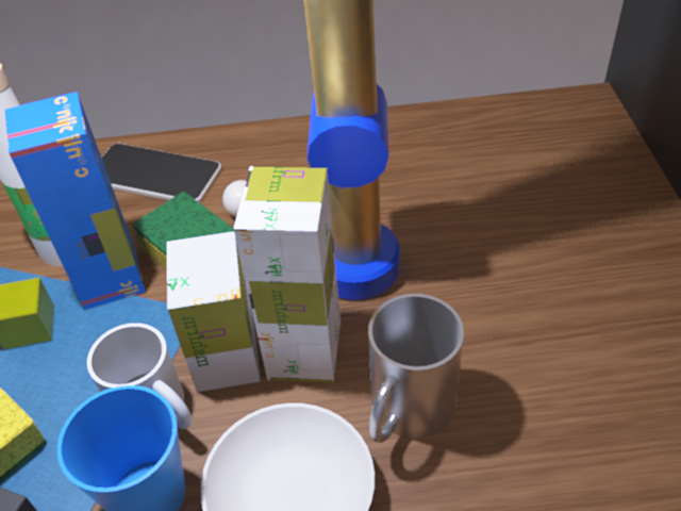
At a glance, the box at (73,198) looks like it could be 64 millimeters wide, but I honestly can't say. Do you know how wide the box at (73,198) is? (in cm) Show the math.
Distance: about 69.7 cm
Edge pixels: (39, 213), (111, 187)
Size in the image = sqrt((111 - 39)^2 + (213 - 187)^2) = 77 px
Focal length: about 760 px
Real size = distance * size in the image / focal length = 69.7 * 77 / 760 = 7.1 cm
